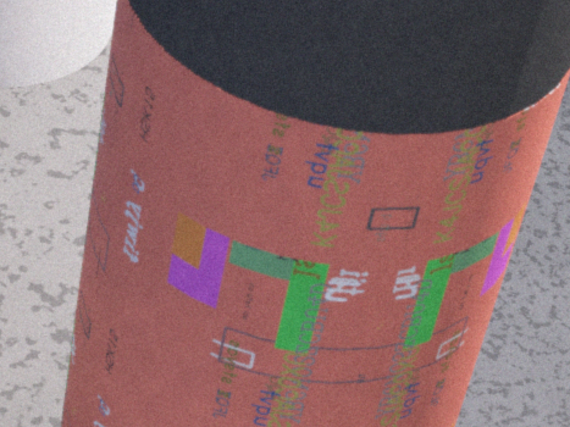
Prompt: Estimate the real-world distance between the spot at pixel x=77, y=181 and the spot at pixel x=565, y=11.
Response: about 23.6 centimeters

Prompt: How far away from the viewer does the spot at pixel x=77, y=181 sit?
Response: about 51.7 centimeters

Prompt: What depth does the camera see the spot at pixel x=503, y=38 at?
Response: about 29.6 centimeters

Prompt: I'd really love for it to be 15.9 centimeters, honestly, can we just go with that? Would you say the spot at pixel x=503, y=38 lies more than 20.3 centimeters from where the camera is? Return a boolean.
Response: true

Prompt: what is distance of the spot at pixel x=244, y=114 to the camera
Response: about 30.3 centimeters

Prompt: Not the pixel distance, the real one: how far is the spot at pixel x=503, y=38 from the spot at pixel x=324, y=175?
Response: about 3.4 centimeters

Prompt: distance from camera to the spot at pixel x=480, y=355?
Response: about 49.2 centimeters

